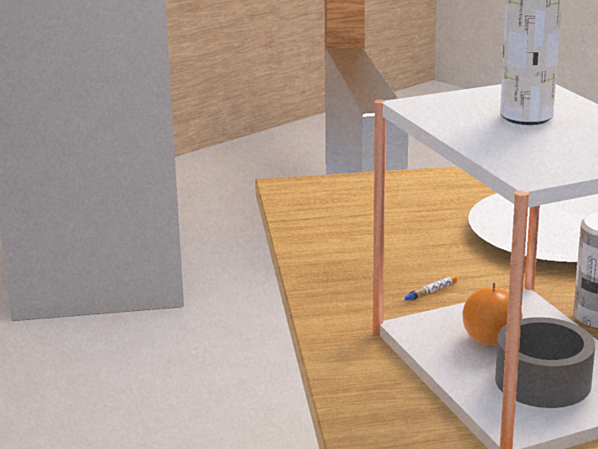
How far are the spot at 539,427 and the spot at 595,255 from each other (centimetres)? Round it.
25

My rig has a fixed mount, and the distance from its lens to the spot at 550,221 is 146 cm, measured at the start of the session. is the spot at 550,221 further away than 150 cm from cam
No

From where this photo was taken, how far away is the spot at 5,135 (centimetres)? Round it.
257

